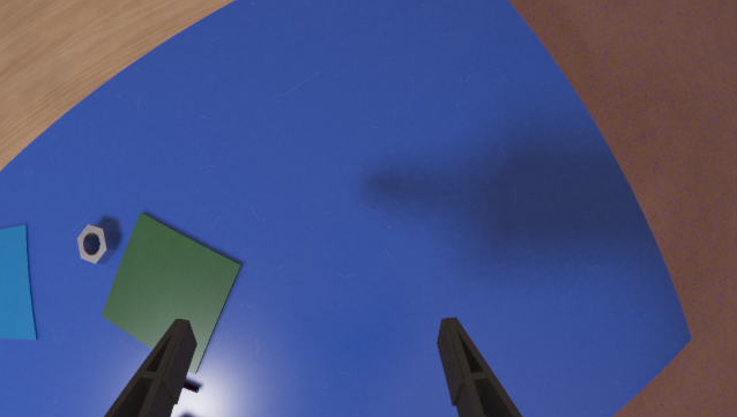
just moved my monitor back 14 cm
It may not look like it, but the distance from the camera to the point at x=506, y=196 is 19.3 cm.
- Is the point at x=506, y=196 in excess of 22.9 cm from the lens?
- no
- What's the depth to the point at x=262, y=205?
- around 18.8 cm
